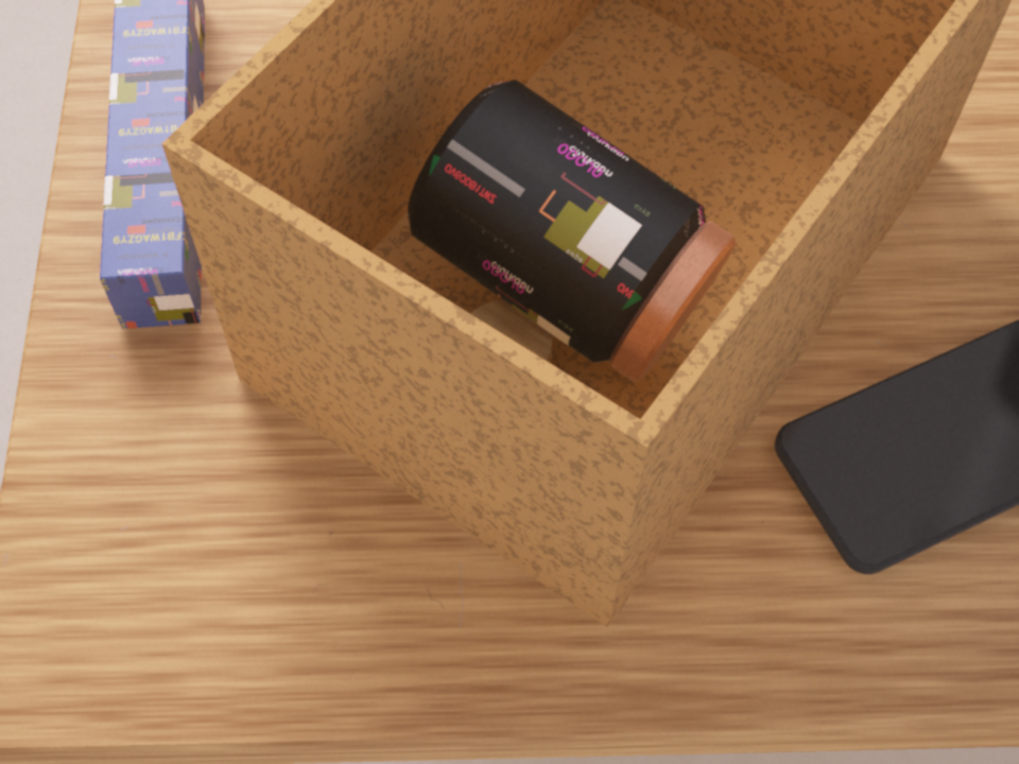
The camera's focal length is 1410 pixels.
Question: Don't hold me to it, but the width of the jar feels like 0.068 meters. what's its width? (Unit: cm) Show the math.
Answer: Distance ≈ 57.9 cm
Edges: (511, 305), (618, 149)
Size in pixels = √((618 - 511)² + (305 - 149)²) = 189 px
Physical size = distance · size in pixels / focal length = 57.9 · 189 / 1410 = 7.8 cm
